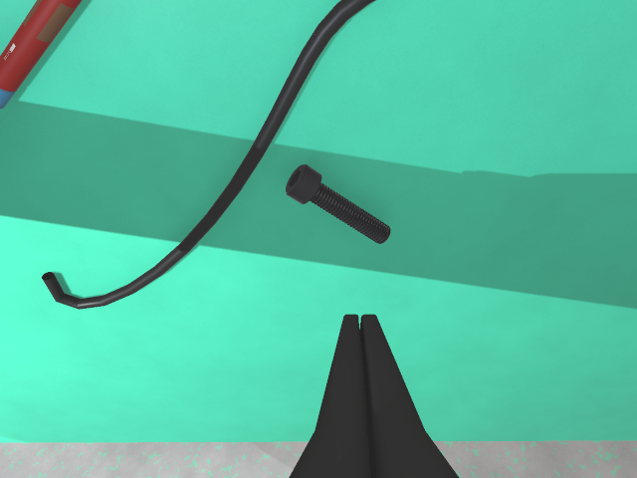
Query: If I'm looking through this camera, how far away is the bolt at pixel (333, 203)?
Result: It's about 18.7 centimeters away.
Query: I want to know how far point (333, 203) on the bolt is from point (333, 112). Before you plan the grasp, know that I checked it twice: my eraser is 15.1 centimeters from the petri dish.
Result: It's about 3.9 centimeters.
